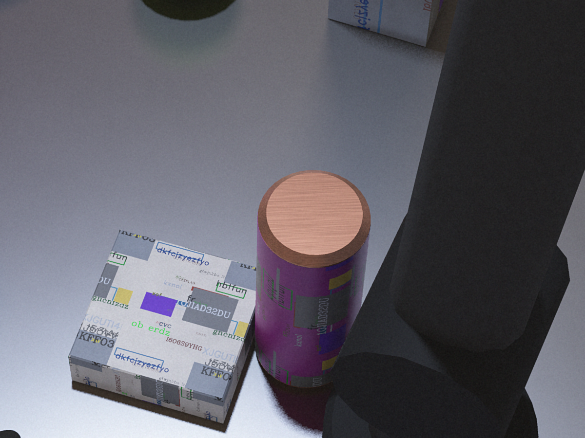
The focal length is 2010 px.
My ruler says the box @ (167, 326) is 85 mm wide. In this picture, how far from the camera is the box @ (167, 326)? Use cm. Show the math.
True span = 8.5 cm (as stated)
Opposite edges: (90, 302), (249, 348)
Apparent span = √((249 − 90)² + (348 − 302)²) = 166 px
Distance from the camera = focal length × true span / apparent span = 2010 × 8.5 / 166 = 102.9 cm
